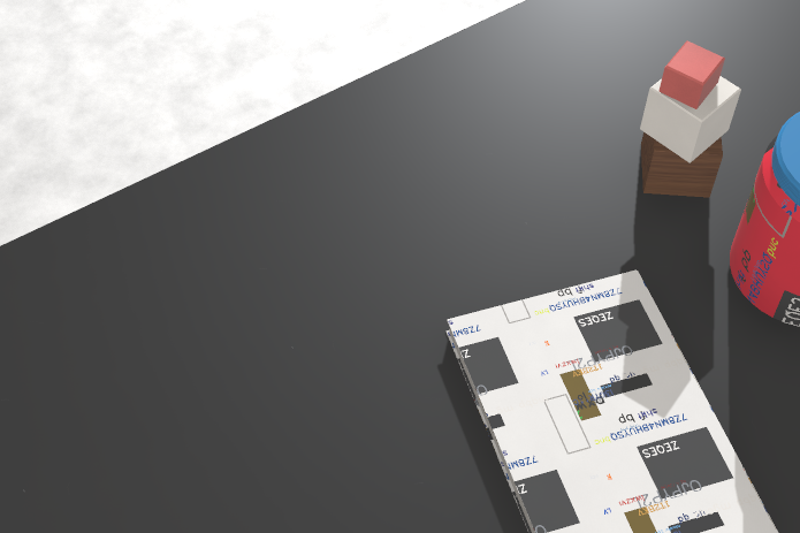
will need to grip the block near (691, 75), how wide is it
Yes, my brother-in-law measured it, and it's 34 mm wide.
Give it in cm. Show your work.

Physical span ≈ 3.4 cm, as given
No estimate is needed, so the answer is 3.4 cm.
